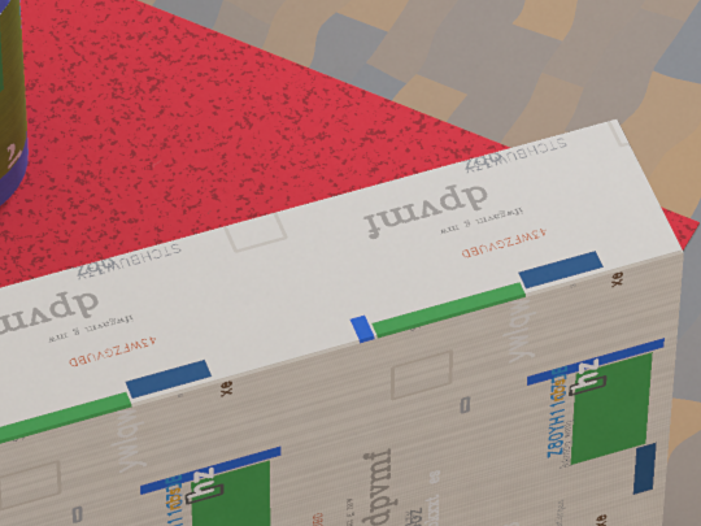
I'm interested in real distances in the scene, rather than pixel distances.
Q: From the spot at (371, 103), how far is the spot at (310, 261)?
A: ~1.4 feet
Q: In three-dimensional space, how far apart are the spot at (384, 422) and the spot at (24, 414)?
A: ~0.4 feet
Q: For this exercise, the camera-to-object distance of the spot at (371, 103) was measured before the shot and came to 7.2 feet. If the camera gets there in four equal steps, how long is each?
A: 1.8 feet
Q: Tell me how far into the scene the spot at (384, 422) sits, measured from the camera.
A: ~5.9 feet
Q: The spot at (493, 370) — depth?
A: ~5.9 feet
